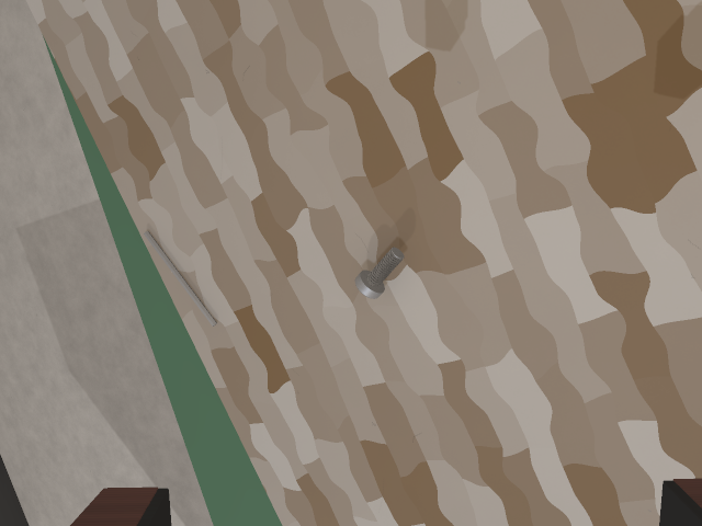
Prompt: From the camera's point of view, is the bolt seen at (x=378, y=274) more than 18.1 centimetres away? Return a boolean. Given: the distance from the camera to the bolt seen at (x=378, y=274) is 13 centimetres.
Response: False.

